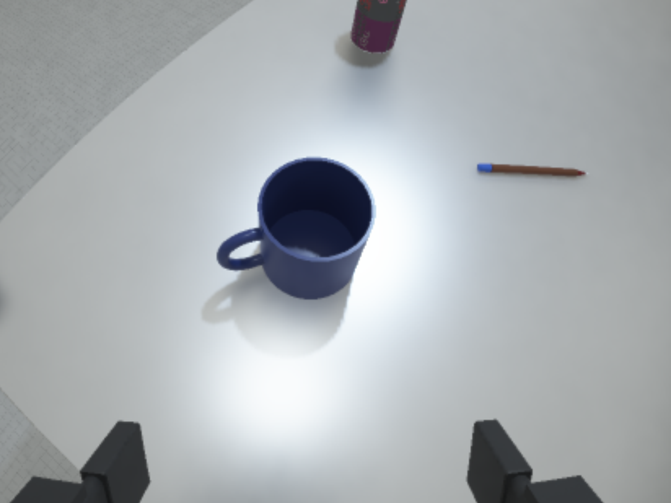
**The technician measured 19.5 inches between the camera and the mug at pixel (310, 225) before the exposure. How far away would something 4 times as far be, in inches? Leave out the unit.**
78

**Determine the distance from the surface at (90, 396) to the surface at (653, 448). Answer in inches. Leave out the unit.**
23.1

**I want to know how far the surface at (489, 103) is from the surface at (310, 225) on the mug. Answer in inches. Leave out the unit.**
11.7

